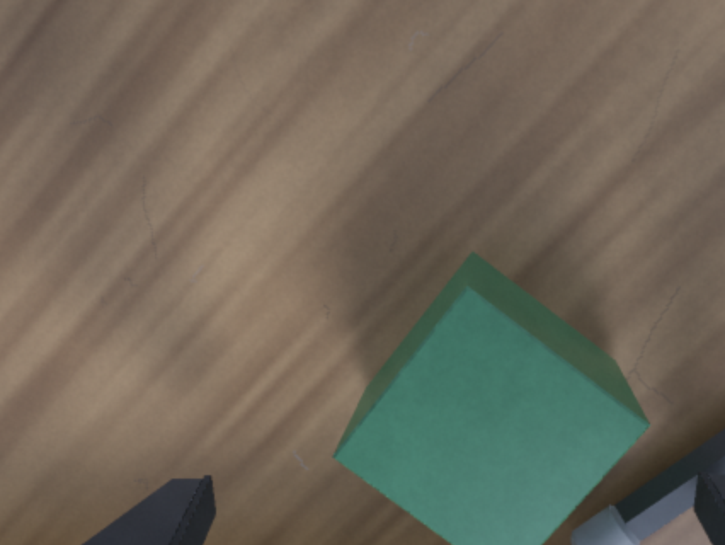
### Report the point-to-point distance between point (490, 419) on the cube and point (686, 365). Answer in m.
0.042m

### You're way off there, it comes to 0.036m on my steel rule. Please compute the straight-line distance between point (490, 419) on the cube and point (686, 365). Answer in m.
0.036m

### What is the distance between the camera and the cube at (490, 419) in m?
0.081m

